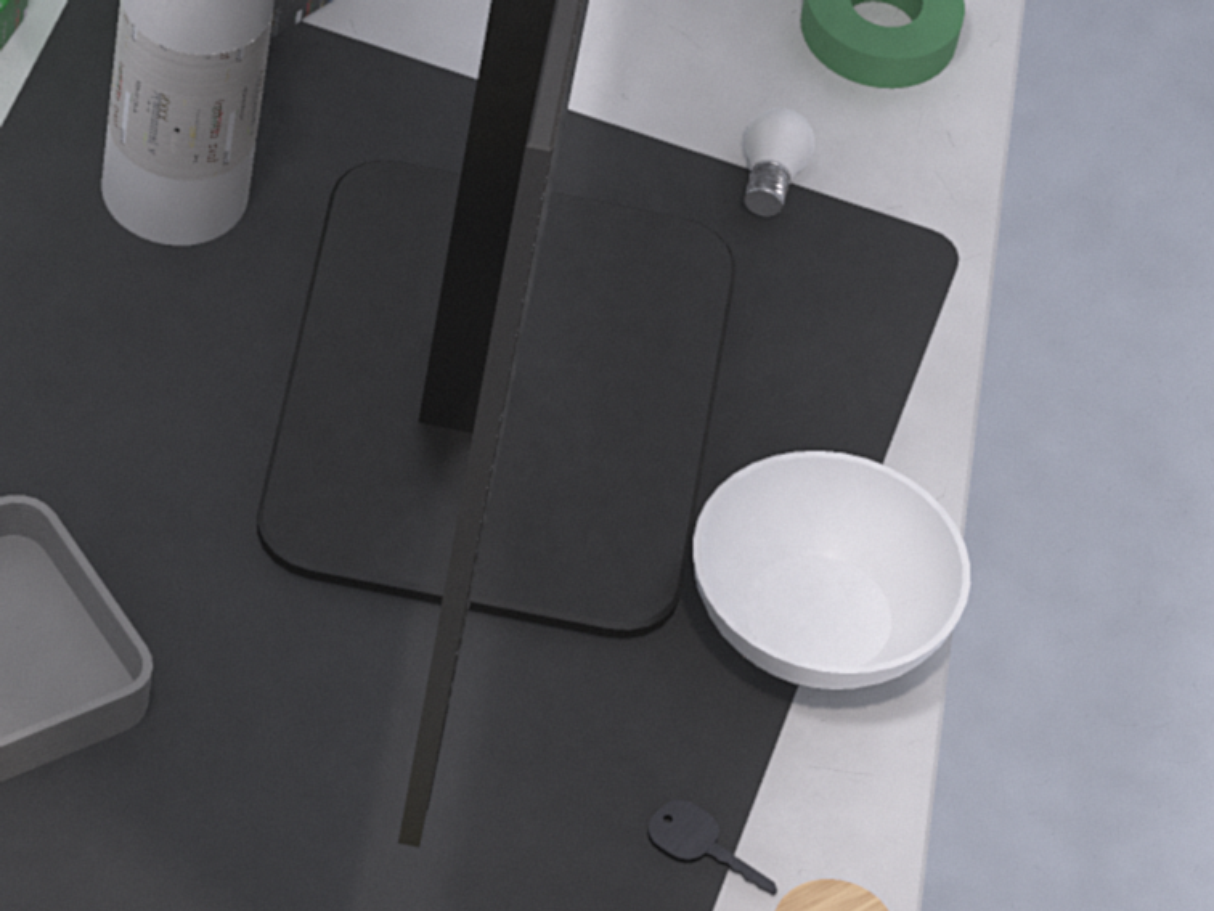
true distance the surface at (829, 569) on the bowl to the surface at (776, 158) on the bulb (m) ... 0.2
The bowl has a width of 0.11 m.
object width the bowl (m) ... 0.11
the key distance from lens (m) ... 2.43
